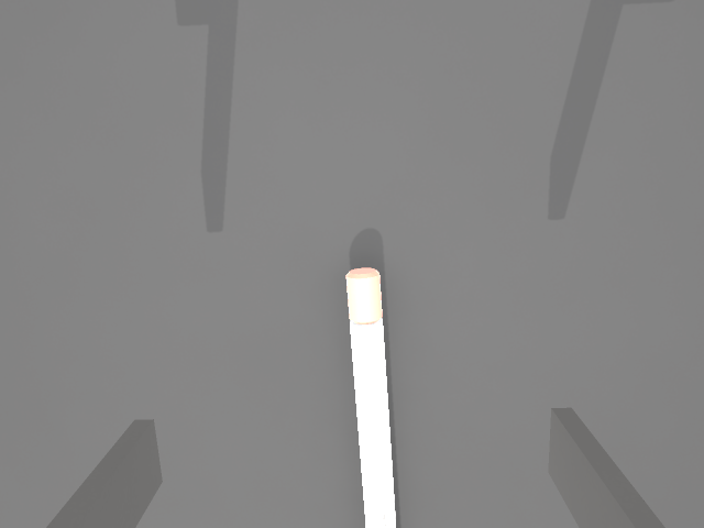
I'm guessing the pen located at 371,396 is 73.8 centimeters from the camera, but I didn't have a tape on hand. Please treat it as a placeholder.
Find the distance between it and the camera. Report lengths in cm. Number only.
15
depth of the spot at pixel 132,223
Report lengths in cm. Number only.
15.1
